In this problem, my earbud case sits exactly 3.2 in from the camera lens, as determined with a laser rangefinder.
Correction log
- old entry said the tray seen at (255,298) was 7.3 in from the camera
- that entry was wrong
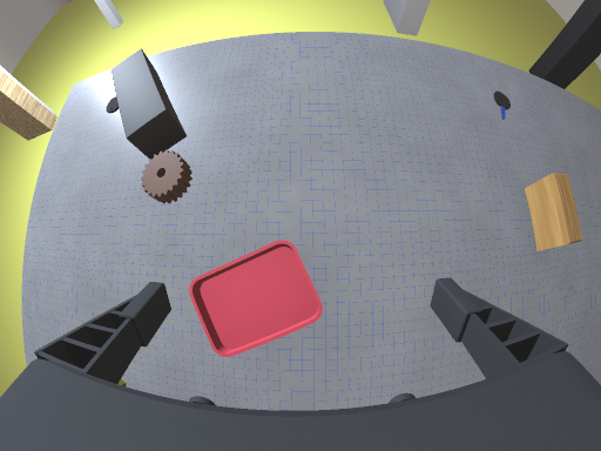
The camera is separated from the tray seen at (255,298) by 8.1 in.
